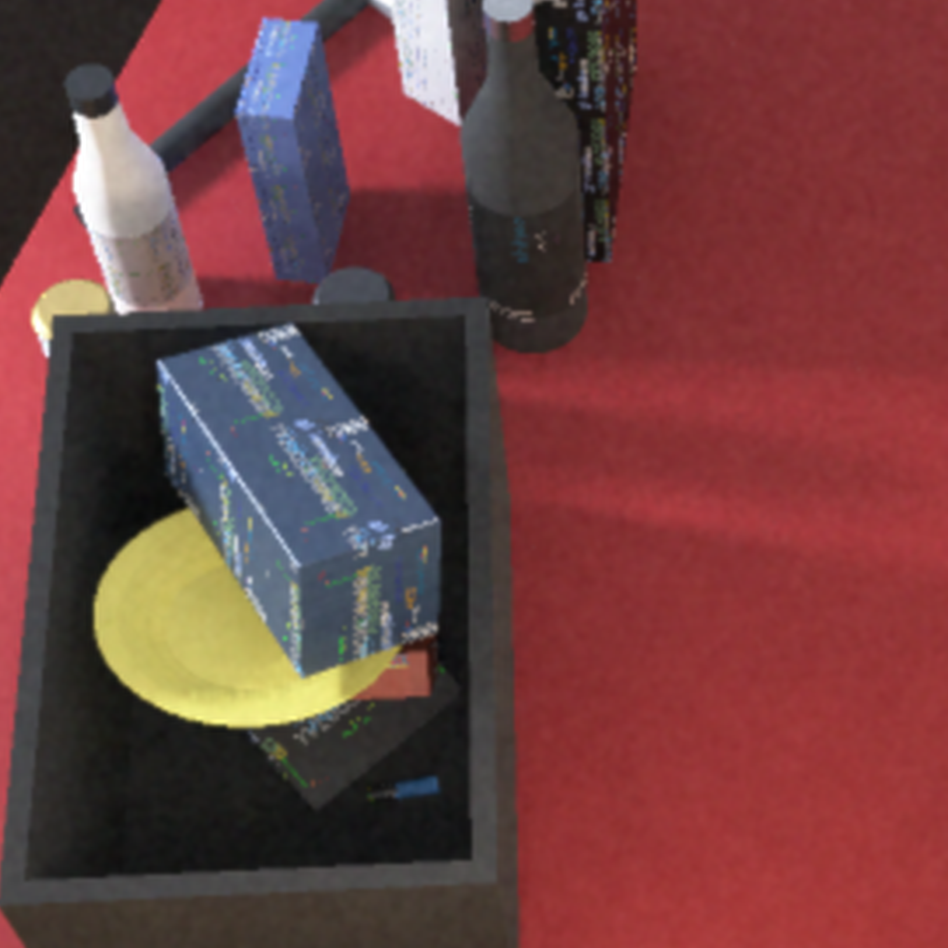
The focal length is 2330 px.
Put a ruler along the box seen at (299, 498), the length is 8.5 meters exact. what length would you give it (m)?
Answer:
Roughly 0.21 meters. The 8.5 meters figure must have the wrong number or unit.
